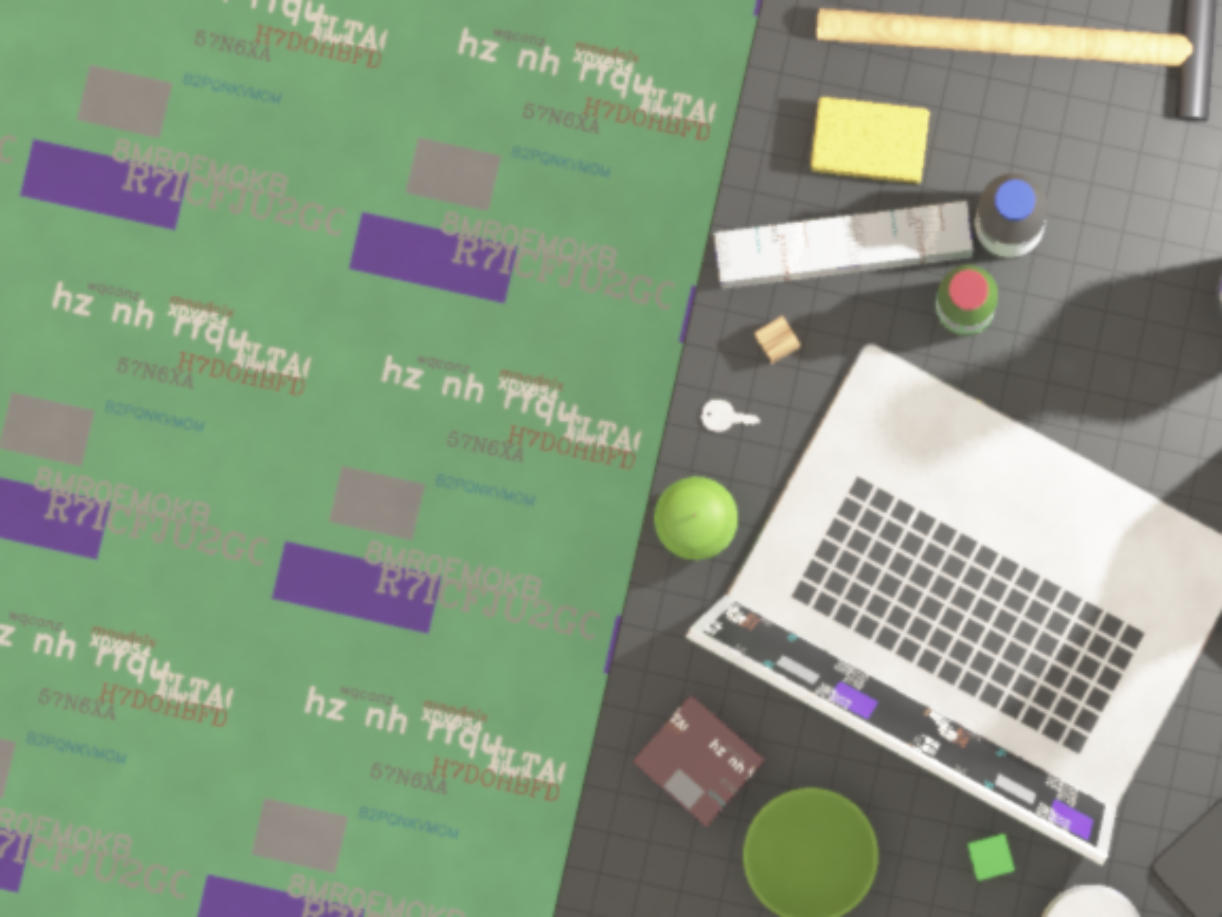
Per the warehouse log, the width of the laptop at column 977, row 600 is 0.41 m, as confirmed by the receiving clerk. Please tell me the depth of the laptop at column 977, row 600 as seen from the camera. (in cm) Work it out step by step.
Real span = 41.0 cm (from the question)
Edges: (784, 492), (1172, 705)
Span in pixels = sqrt((1172 - 784)^2 + (705 - 492)^2) = 443 px
Focal length ≈ 4180 px
Depth = focal length * real span / span in pixels = 4180 * 41.0 / 443 = 386.9 cm
